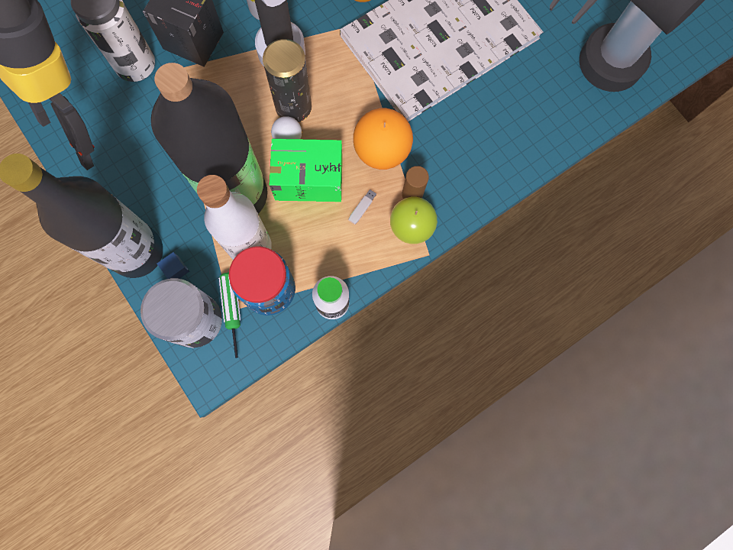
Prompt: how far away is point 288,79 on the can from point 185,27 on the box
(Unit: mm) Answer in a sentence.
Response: The 3D distance between point 185,27 on the box and point 288,79 on the can comes to 174mm.

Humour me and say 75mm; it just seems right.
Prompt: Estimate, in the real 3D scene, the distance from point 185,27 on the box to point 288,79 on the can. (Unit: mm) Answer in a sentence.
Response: The Euclidean distance from point 185,27 on the box to point 288,79 on the can measures 174mm.

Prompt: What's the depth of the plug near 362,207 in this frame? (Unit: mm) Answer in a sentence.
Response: In camera coordinates, the plug near 362,207 has a depth of 840mm.

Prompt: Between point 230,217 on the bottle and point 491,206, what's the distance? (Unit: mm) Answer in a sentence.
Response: The direct distance between point 230,217 on the bottle and point 491,206 works out to 382mm.

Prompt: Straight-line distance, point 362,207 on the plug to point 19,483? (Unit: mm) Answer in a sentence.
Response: The Euclidean distance from point 362,207 on the plug to point 19,483 measures 1089mm.

